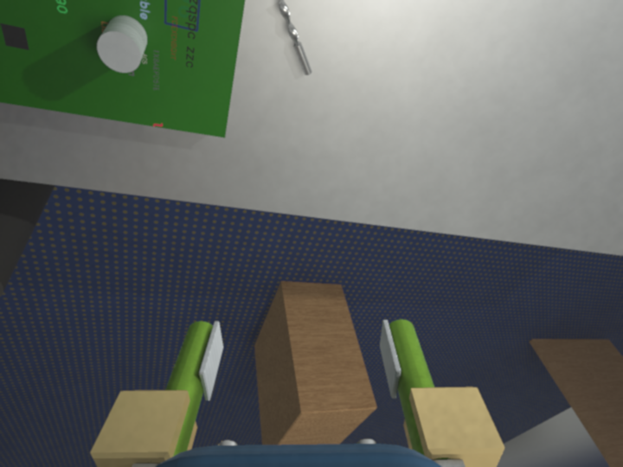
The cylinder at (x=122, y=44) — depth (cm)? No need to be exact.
28 cm
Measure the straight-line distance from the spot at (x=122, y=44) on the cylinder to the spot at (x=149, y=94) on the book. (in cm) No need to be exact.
7 cm
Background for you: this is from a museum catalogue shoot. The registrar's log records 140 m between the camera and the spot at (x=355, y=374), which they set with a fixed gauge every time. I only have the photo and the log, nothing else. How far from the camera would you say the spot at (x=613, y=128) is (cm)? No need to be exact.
51 cm
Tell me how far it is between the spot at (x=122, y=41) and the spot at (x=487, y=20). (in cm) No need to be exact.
34 cm
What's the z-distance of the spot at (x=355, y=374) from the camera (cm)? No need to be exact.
Roughly 142 cm. The 140 m figure must have the wrong number or unit.
